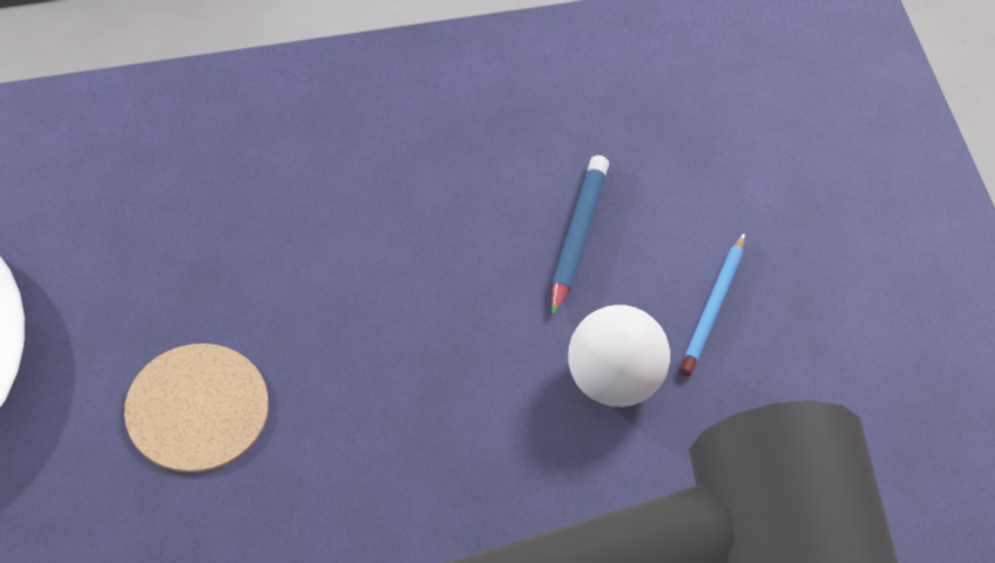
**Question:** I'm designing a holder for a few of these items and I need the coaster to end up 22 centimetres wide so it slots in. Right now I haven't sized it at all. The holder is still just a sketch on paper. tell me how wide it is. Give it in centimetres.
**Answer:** 9.4cm

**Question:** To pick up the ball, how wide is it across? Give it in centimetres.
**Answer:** 6.4cm

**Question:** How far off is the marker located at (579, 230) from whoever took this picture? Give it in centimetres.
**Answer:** 112.3cm

